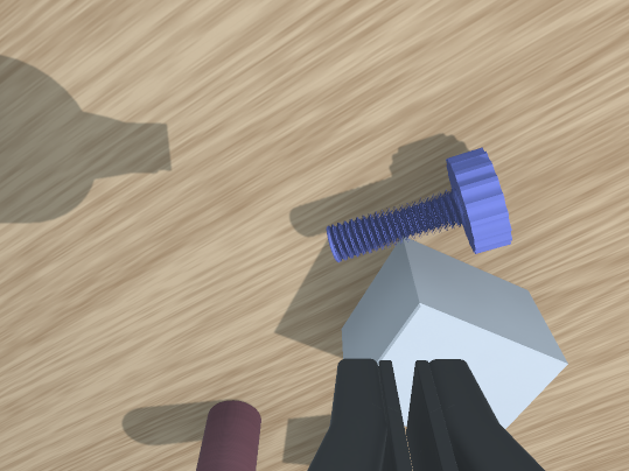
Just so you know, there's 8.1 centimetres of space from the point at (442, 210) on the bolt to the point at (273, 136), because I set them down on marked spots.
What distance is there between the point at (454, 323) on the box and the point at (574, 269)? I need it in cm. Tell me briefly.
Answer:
Straight line: 9.3 centimetres.
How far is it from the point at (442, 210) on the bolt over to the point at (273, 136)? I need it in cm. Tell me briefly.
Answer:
I get 8.1 centimetres.
